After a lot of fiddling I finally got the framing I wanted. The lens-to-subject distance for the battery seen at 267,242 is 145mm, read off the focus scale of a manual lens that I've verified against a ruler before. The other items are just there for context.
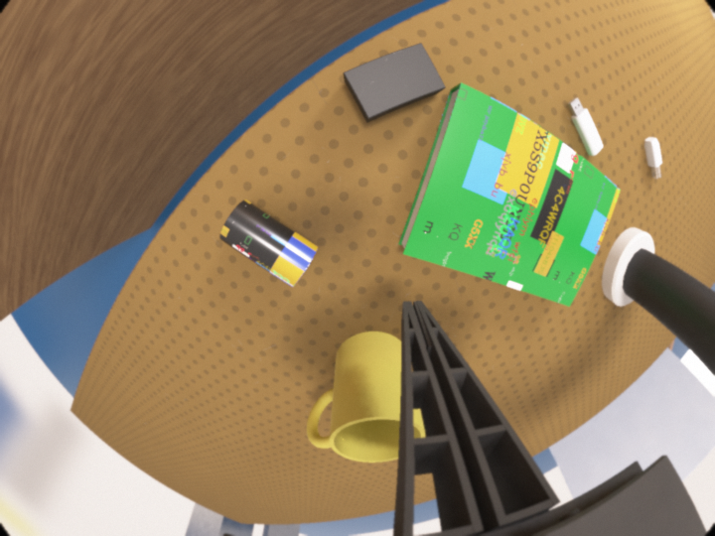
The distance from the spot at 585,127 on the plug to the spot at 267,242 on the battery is 232mm.
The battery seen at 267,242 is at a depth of 145mm.
